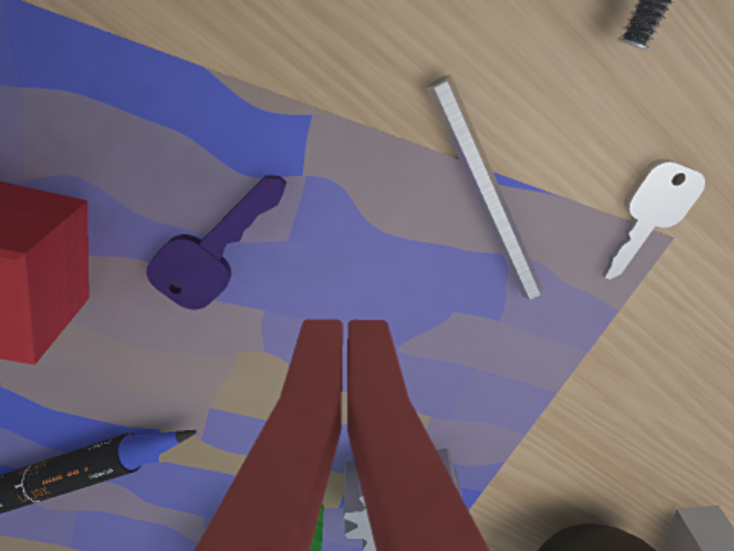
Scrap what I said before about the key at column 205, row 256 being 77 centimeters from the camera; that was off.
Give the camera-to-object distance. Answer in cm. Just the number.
15
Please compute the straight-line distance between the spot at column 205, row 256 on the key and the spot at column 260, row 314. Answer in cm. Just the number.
3
